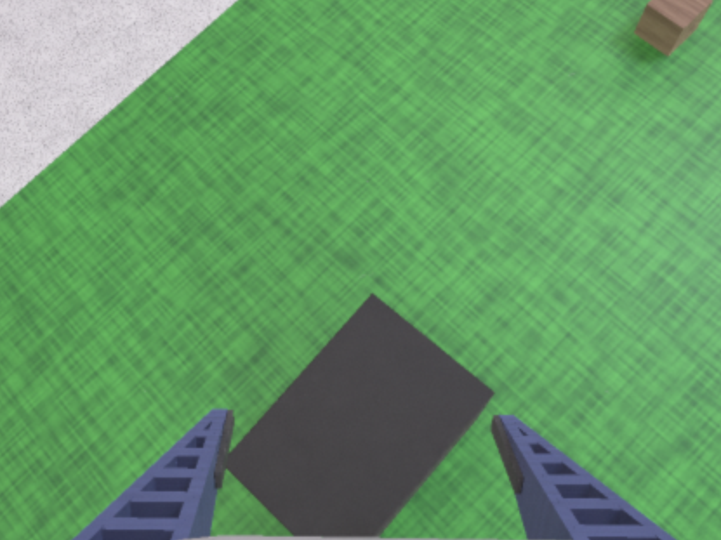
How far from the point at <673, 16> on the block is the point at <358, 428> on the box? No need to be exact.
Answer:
Approx. 28 cm
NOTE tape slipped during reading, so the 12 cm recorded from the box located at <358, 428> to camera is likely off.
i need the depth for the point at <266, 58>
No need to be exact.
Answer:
Approx. 41 cm
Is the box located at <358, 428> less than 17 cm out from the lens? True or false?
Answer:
False
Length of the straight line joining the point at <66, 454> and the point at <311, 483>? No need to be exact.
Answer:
Approx. 17 cm
